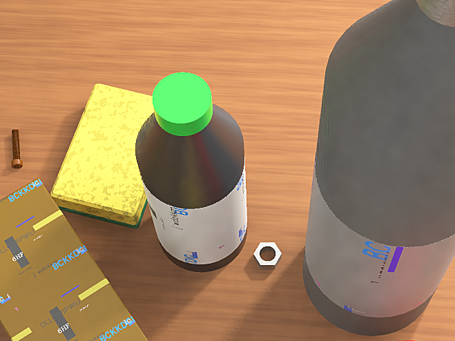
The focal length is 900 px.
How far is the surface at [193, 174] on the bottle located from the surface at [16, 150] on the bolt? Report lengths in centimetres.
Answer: Approx. 20.3 cm.
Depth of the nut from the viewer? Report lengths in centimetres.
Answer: Approx. 60 cm.
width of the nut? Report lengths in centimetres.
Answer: Approx. 1.8 cm.
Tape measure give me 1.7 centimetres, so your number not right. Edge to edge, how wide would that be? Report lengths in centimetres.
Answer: 1.7 cm.
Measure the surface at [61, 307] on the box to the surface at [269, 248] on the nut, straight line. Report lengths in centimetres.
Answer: Approx. 14.1 cm.
